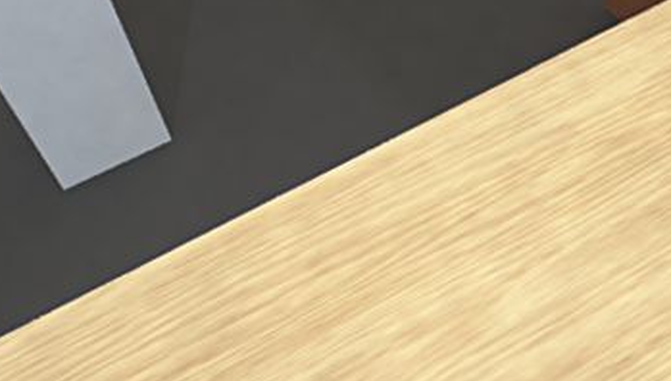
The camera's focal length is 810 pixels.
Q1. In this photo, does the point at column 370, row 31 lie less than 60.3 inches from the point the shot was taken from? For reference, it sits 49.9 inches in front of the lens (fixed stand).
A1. Yes

